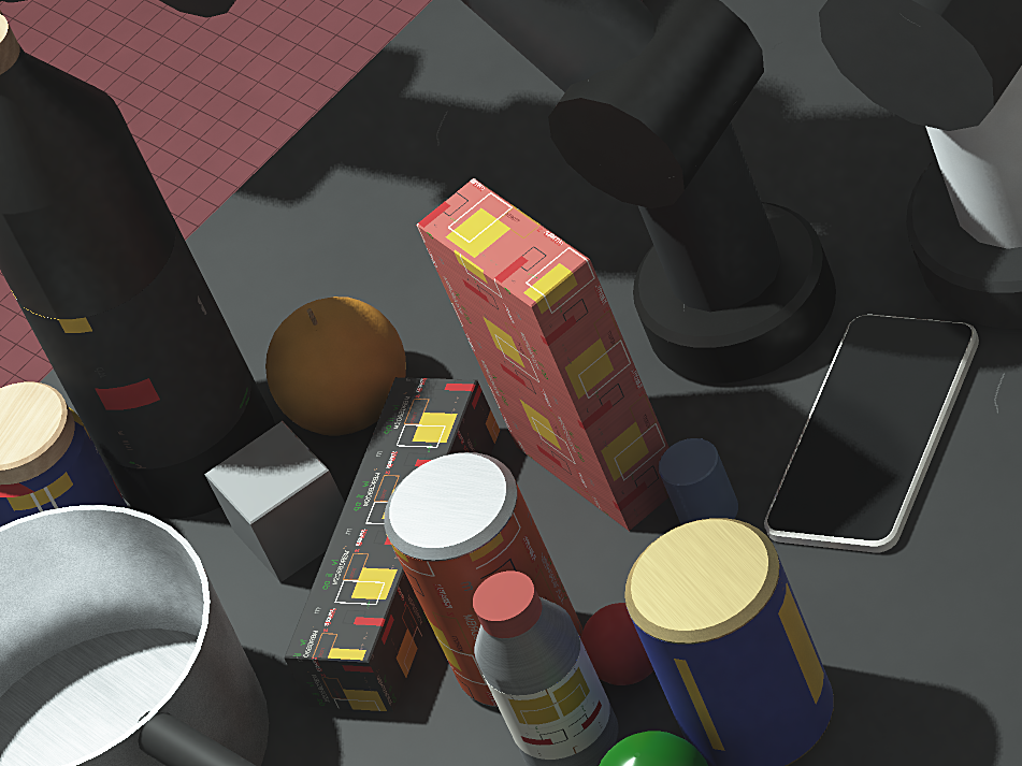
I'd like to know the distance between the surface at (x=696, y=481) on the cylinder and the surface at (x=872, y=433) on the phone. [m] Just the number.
0.1
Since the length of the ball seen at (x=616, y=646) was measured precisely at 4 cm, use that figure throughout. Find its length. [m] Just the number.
0.04
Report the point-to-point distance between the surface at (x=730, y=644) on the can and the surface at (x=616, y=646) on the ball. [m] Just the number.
0.12
